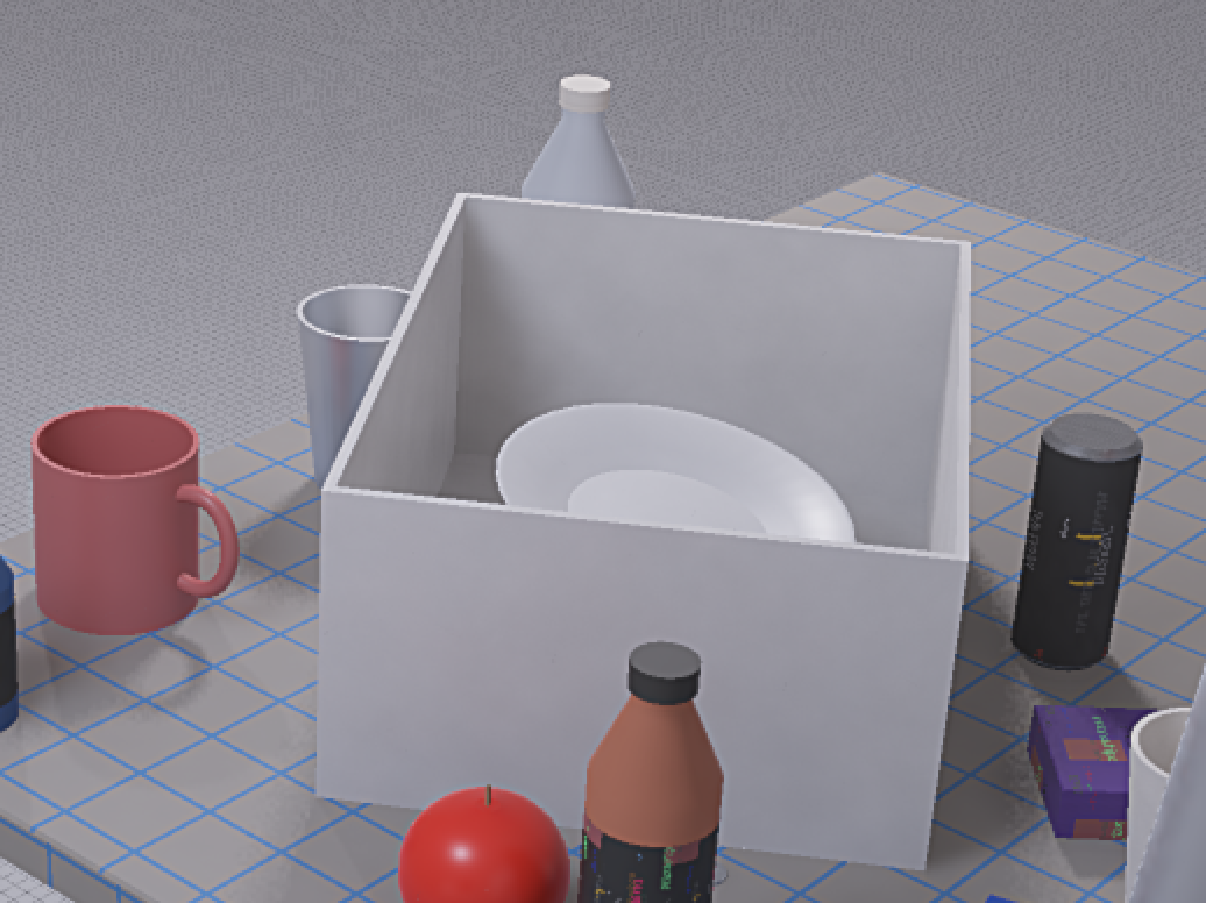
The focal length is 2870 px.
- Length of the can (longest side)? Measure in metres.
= 0.14
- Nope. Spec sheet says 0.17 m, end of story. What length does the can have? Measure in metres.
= 0.17
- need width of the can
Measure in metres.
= 0.06
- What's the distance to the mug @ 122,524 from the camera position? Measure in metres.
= 1.84
